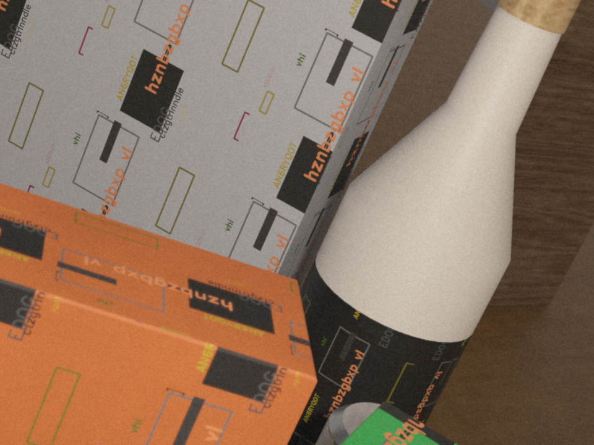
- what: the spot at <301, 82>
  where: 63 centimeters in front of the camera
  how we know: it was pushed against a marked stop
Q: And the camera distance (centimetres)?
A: 63 centimeters.
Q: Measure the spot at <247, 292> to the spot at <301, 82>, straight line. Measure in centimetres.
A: 21.1 centimeters.
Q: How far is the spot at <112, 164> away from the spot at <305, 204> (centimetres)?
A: 9.5 centimeters.
